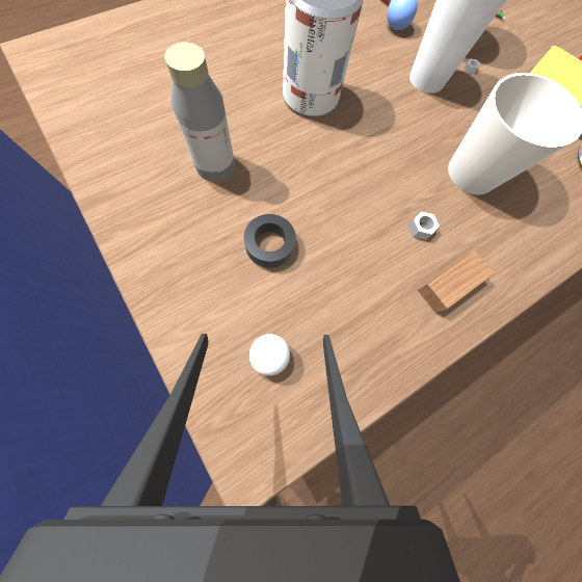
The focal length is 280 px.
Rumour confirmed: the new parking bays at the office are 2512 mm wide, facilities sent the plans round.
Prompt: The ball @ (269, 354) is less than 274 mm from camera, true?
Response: Yep

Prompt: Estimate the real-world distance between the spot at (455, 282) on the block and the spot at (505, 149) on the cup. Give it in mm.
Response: 133 mm

